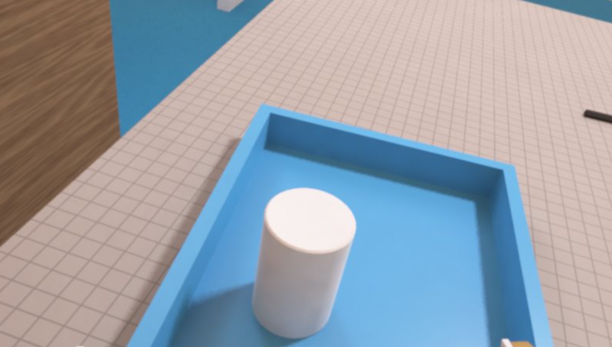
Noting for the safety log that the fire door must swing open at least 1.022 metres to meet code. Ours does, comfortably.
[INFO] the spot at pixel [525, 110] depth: 0.417 metres
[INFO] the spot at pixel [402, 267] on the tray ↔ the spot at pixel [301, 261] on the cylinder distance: 0.088 metres
